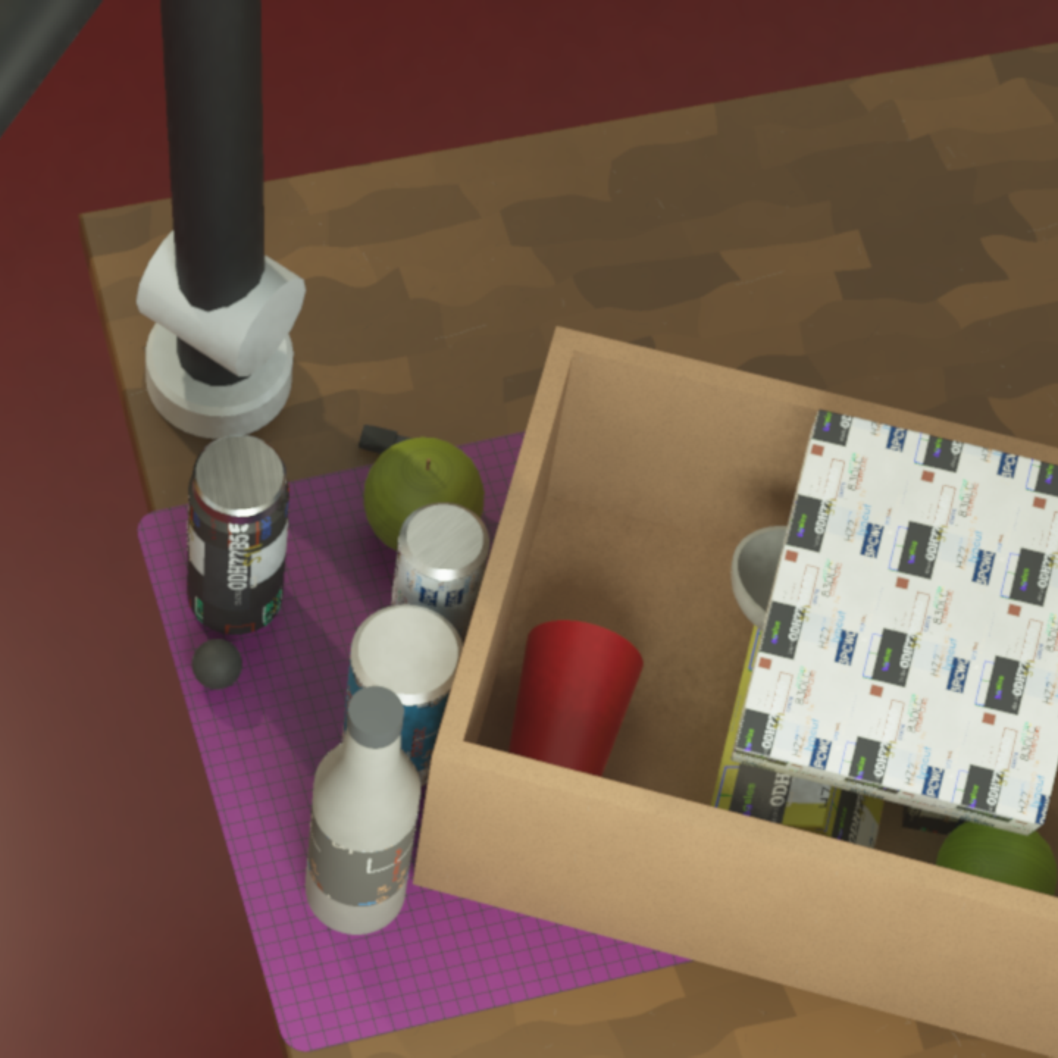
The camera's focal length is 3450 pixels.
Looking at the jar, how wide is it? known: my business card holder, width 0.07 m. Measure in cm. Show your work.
Distance from the camera ≈ 205.5 cm
Edges: (189, 533), (286, 536)
Apparent span = √((286 - 189)² + (536 - 533)²) = 97 px
Actual span = distance from the camera · apparent span / focal length = 205.5 · 97 / 3450 = 5.8 cm
